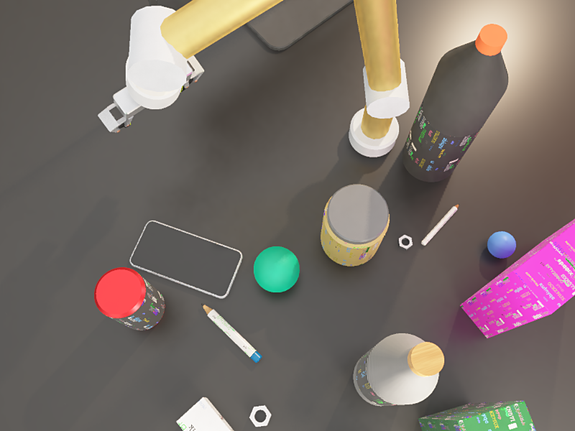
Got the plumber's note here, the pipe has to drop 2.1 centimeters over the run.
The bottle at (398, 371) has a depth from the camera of 57.2 centimeters.
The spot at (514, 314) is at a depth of 68.8 centimeters.
